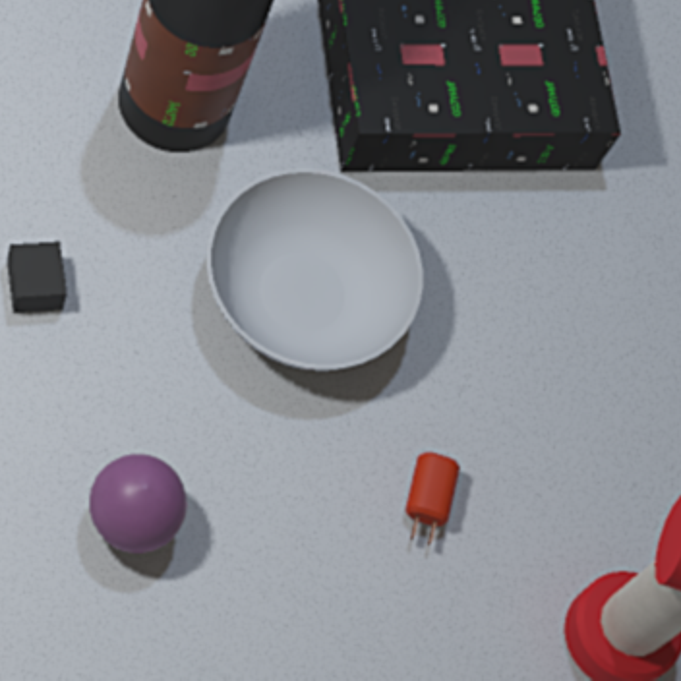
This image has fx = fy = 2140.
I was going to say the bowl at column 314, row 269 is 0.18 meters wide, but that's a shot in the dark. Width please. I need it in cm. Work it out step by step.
Distance ≈ 153.2 cm
Edges: (217, 221), (412, 318)
Size in the image = sqrt((412 - 217)^2 + (318 - 221)^2) = 218 px
Physical size = distance * size in the image / focal length = 153.2 * 218 / 2140 = 15.6 cm
